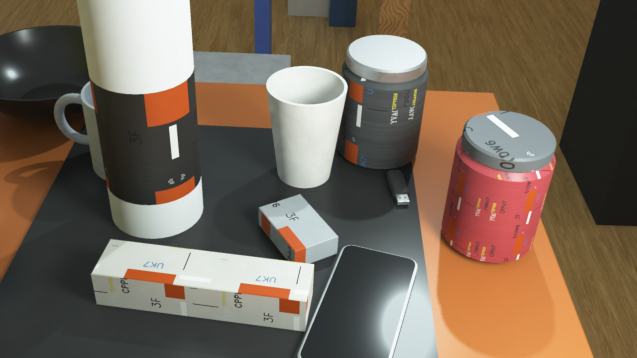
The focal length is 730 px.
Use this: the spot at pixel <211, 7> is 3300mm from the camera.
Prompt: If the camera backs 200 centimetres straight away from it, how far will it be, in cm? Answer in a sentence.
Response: That would be 530 centimetres.

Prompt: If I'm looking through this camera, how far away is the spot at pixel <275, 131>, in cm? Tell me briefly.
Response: Depth: 72 centimetres.

